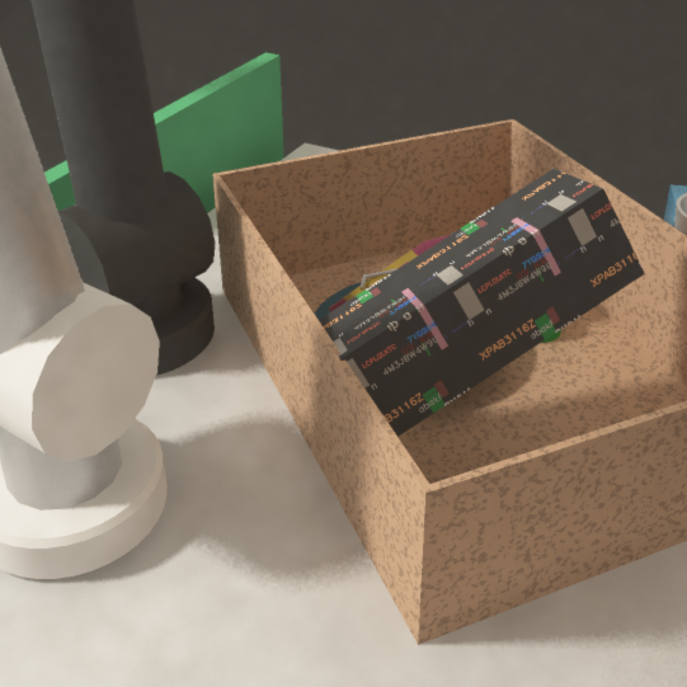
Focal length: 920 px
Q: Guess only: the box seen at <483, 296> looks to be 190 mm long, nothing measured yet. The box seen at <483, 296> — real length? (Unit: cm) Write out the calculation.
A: Depth ≈ 57.9 cm
Edges: (358, 378), (613, 211)
Size in the image = sqrt((613 - 358)^2 + (378 - 211)^2) = 305 px
Actual size = depth * size in the image / focal length = 57.9 * 305 / 920 = 19.2 cm
